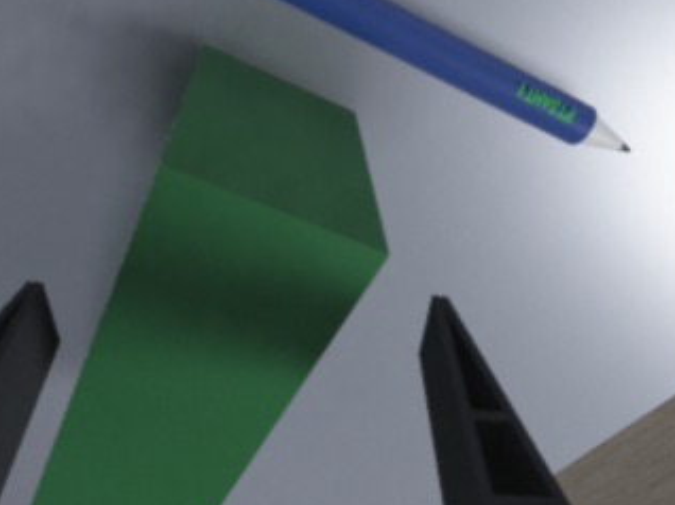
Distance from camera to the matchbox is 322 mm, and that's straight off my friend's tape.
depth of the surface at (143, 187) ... 154 mm
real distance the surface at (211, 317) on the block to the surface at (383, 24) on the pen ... 68 mm
